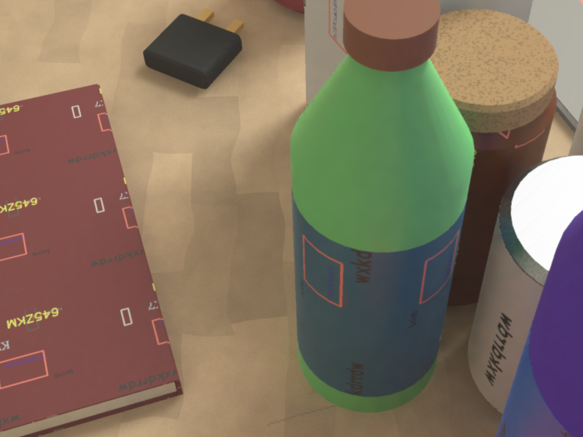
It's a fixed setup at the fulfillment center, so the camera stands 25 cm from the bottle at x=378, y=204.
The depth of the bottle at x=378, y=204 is 25 cm.
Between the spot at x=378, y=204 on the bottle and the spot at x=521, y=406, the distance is 6.3 cm.
